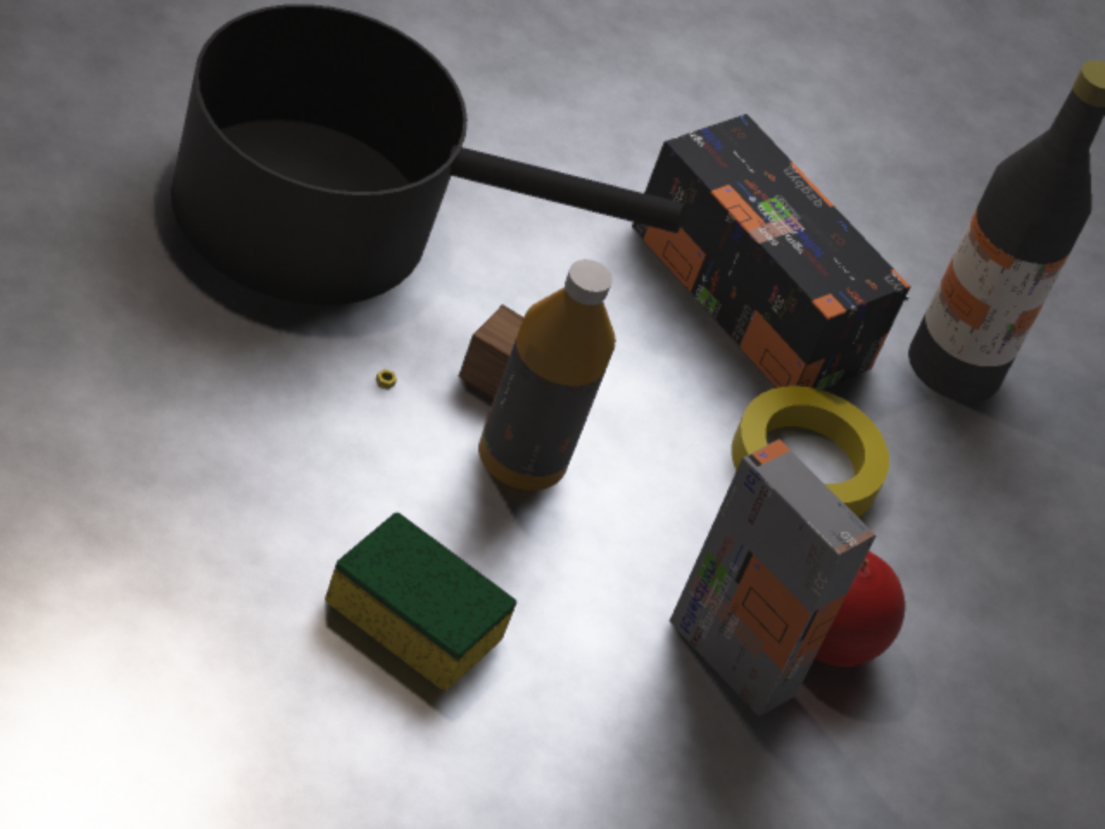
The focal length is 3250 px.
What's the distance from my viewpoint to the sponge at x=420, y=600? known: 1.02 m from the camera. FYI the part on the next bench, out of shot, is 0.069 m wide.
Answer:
1.02 m
